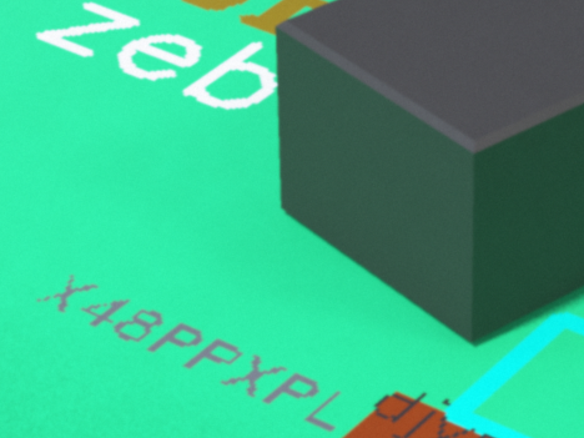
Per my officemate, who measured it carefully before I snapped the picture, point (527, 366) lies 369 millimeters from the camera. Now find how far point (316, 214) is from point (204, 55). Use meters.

0.05

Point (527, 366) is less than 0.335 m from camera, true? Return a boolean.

false

